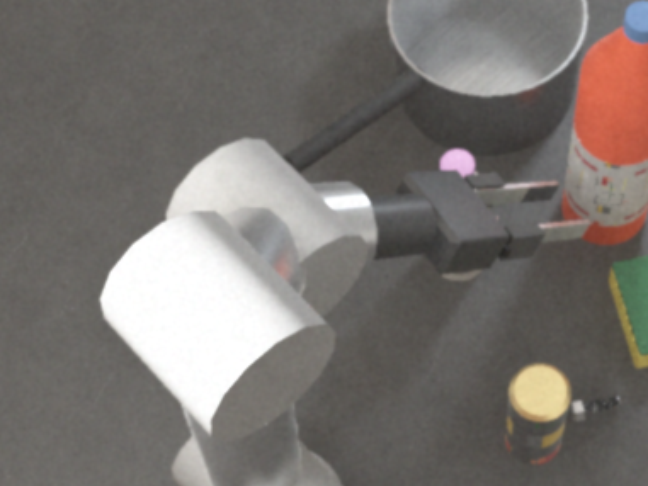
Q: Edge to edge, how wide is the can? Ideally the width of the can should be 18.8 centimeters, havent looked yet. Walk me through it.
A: Depth ≈ 103.3 cm
Endpoints: (509, 408), (565, 420)
Apparent size = √((565 - 509)² + (420 - 408)²) = 57 px
Focal length ≈ 1210 px
Actual size = depth · apparent size / focal length = 103.3 · 57 / 1210 = 4.9 cm
